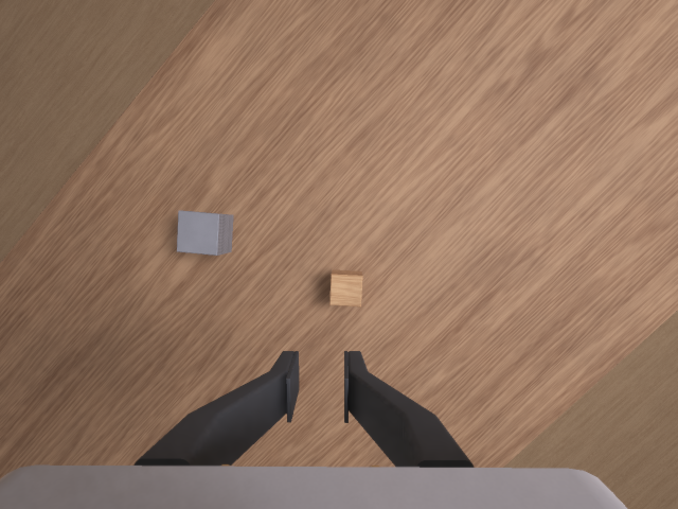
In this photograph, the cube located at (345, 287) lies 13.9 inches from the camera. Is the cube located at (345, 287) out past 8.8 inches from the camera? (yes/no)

yes

